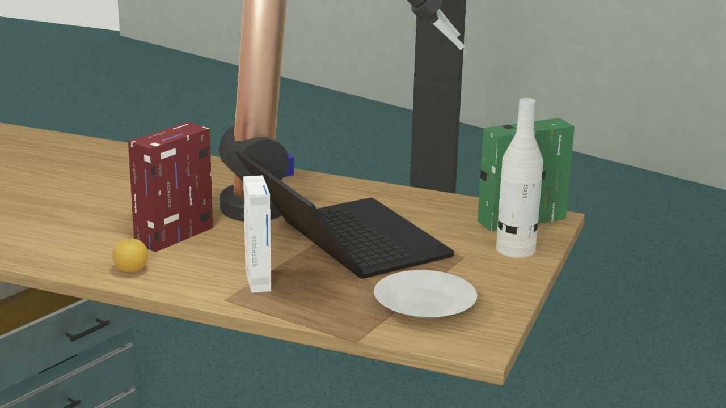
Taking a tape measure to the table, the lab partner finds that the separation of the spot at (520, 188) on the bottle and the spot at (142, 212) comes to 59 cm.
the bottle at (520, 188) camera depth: 178 cm
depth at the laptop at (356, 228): 189 cm
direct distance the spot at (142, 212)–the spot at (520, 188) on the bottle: 59 cm
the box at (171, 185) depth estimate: 181 cm
